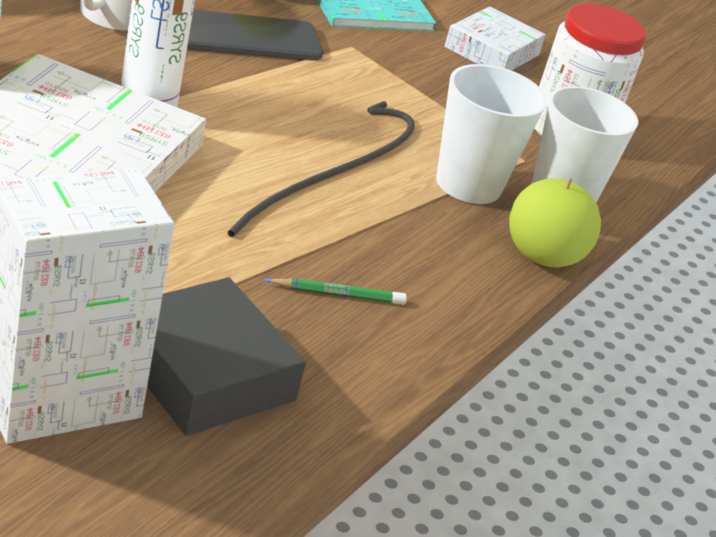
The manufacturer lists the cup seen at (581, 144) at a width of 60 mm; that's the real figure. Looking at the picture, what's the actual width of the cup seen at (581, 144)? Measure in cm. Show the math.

True size ≈ 6.0 cm, as given
So the width is 6.0 cm.
